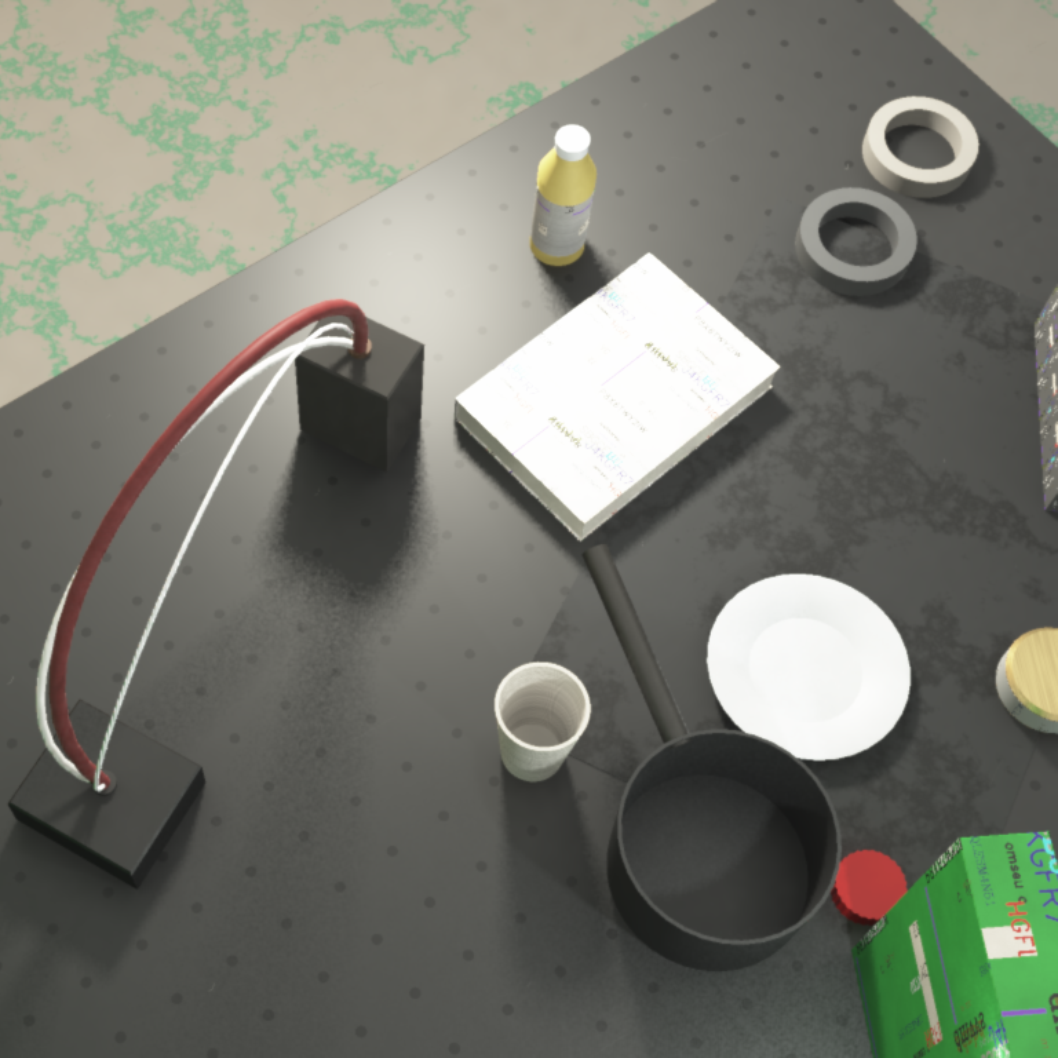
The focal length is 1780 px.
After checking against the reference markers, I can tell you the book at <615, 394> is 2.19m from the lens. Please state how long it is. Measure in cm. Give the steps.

Distance = 219.0 cm (your figure)
Edge pixels: (512, 474), (714, 311)
Apparent size = sqrt((714 - 512)^2 + (474 - 311)^2) = 260 px
True size = distance * apparent size / focal length = 219.0 * 260 / 1780 = 32.0 cm
